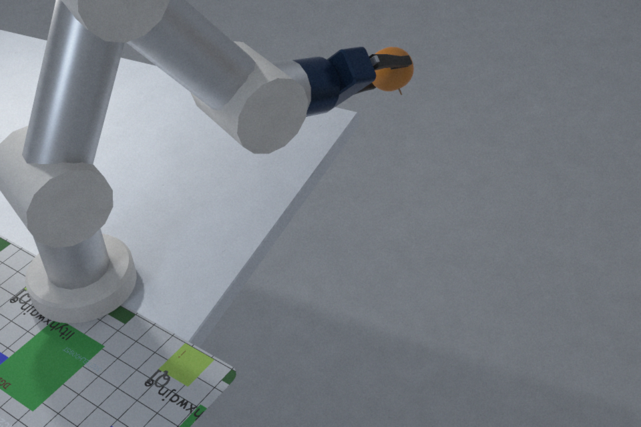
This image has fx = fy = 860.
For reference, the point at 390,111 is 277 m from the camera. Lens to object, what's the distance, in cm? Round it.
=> It looks closer to 277 centimetres, so I'd double-check that 277 m.
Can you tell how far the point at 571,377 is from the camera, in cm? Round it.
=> 196 centimetres
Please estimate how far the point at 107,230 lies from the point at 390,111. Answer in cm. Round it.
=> 171 centimetres
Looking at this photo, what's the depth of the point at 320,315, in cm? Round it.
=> 213 centimetres
